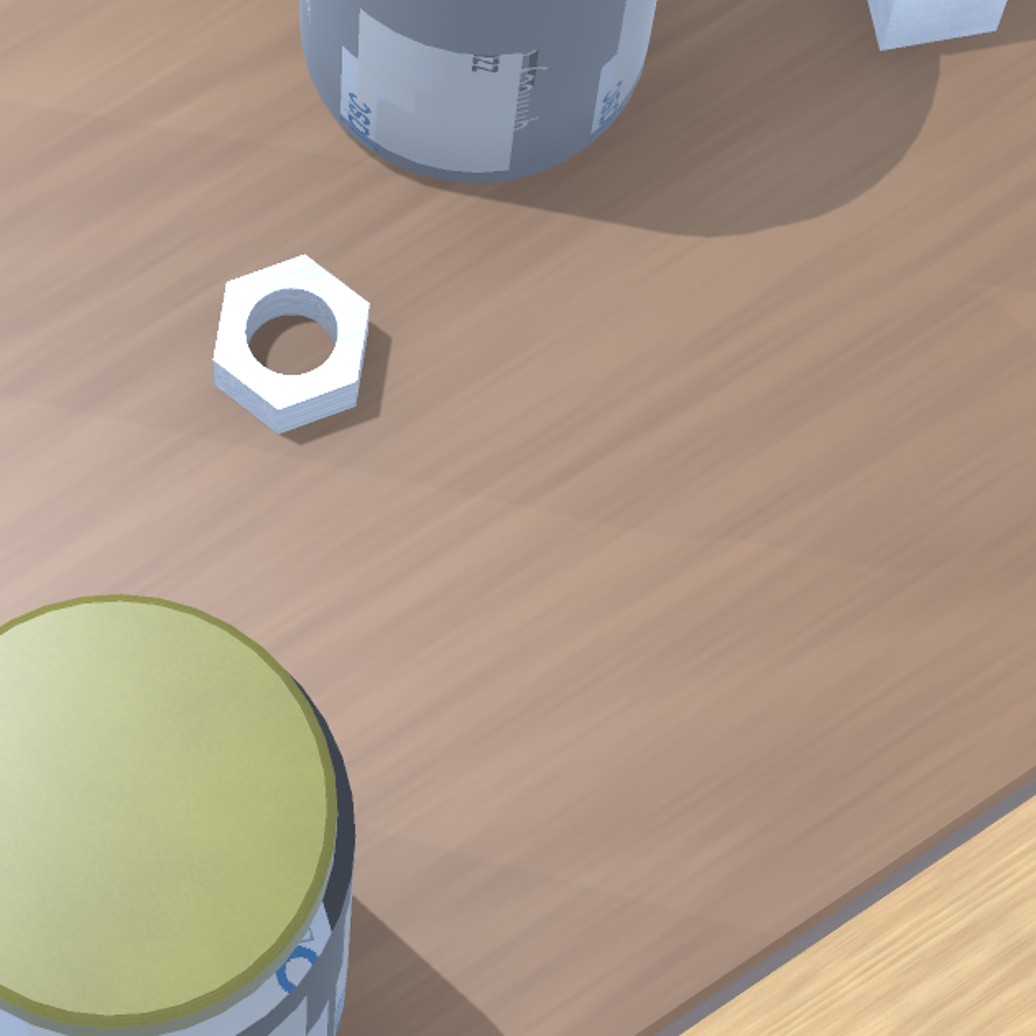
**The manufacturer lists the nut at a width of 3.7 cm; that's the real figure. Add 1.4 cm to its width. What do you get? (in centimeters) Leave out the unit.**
5.1

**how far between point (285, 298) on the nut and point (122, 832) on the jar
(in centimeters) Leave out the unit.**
24.6

